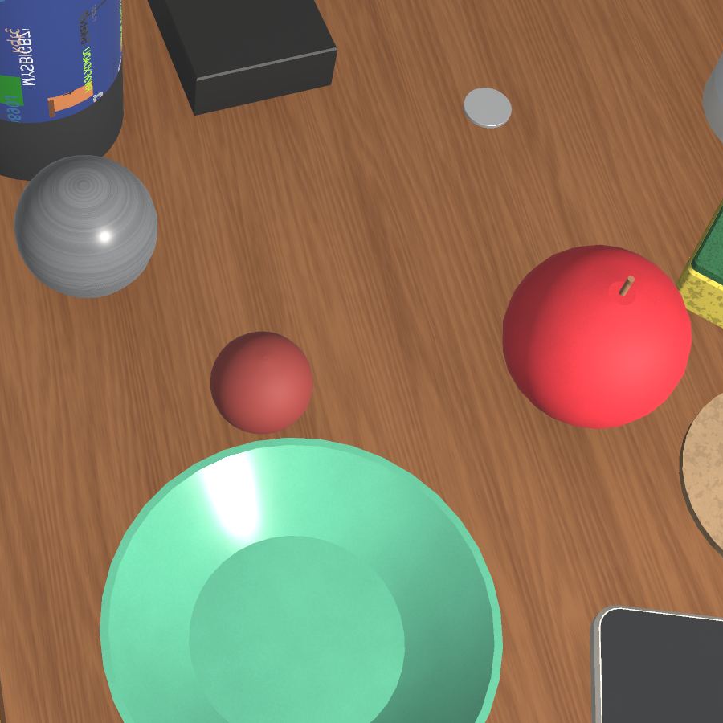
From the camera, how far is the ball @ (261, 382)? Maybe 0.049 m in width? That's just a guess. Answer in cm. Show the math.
Physical span ≈ 3.9 cm
Edge pixels: (225, 418), (297, 346)
Span in pixels = √((297 − 225)² + (418 − 346)²) = 102 px
Focal length ≈ 1320 px
Distance from the camera = focal length × physical span ÷ span in pixels = 1320 × 3.9 ÷ 102 = 50.5 cm
